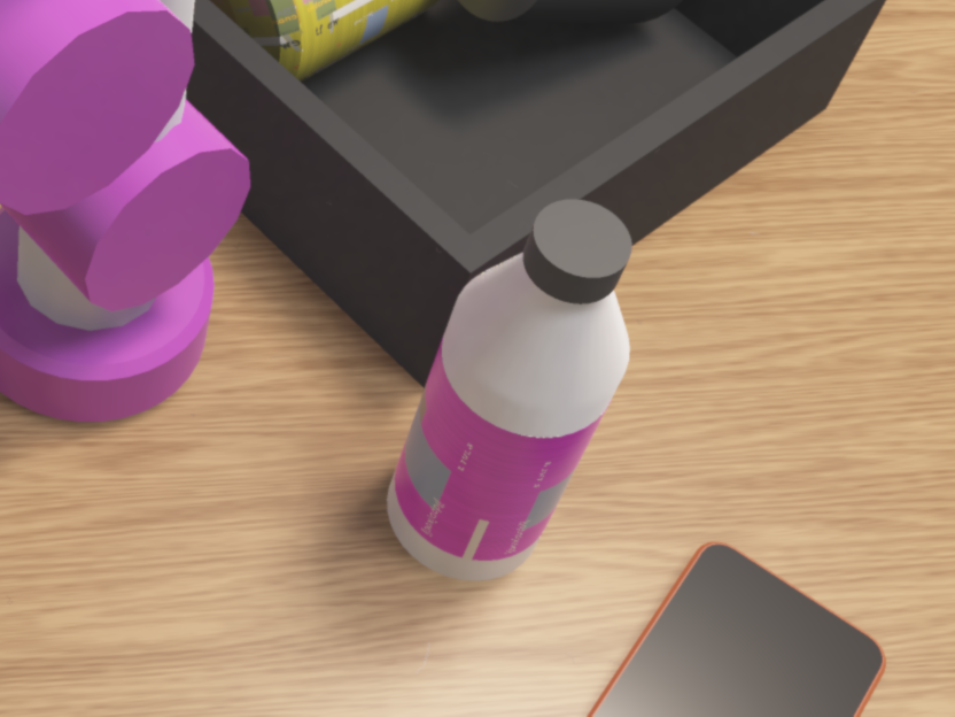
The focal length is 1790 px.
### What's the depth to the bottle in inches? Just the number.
21.8

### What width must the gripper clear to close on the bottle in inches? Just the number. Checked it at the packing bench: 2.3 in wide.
2.3

